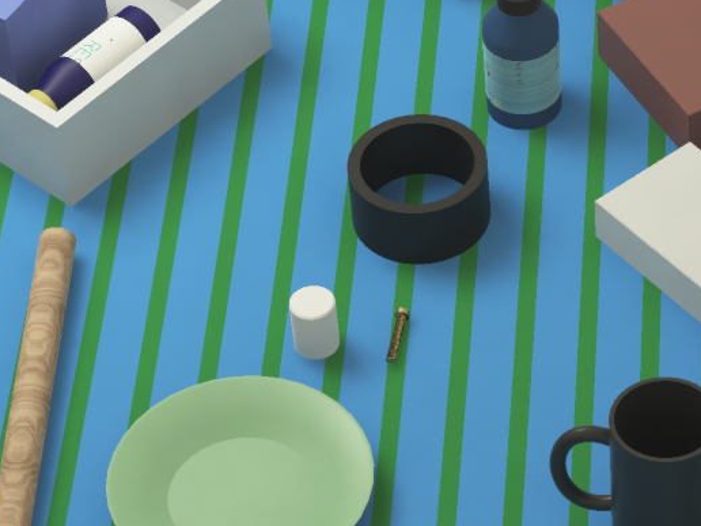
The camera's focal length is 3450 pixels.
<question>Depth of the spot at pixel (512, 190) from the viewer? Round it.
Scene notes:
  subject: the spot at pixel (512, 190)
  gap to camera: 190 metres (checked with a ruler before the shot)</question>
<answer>Roughly 2.3 metres. The 190 metres figure must have the wrong number or unit.</answer>
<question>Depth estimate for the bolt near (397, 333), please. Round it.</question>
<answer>It's 2.2 metres away.</answer>
